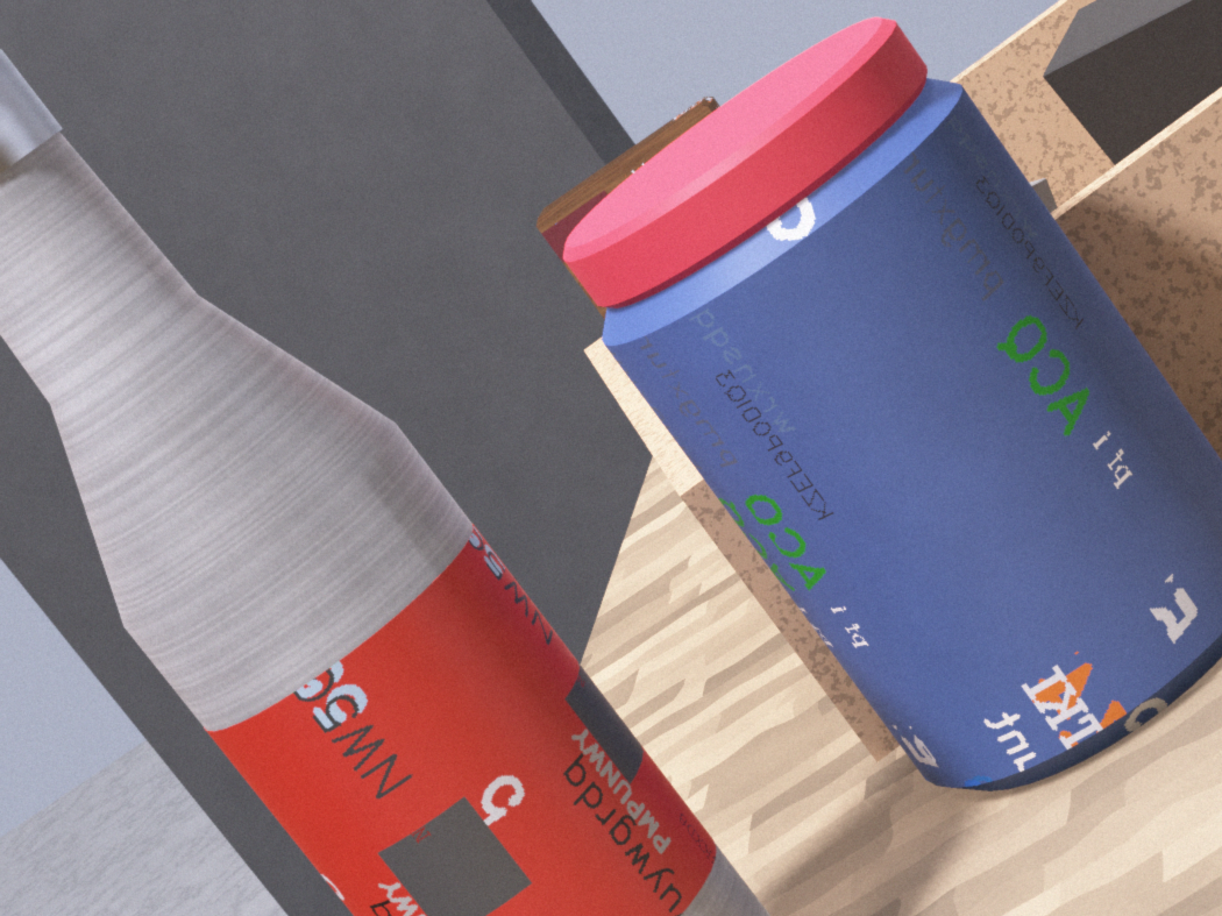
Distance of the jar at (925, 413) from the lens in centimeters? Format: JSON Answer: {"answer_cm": 59.6}
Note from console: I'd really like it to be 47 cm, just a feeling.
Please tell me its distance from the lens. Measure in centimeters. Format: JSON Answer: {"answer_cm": 59.6}
